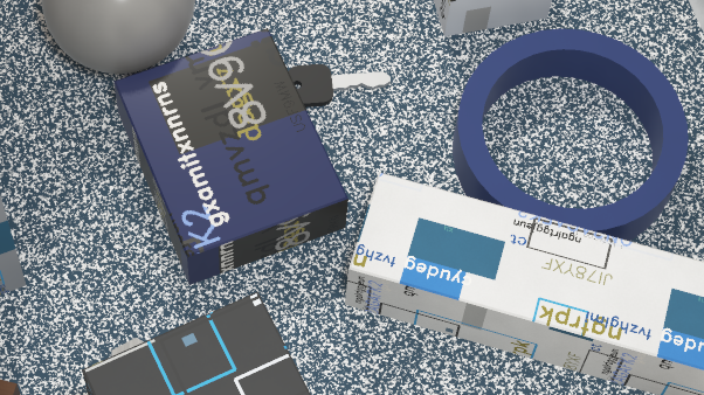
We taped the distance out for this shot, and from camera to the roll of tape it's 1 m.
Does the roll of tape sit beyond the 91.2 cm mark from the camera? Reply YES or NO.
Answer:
YES
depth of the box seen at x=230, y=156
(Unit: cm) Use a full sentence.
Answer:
The box seen at x=230, y=156 has a depth from the camera of 95.2 cm.
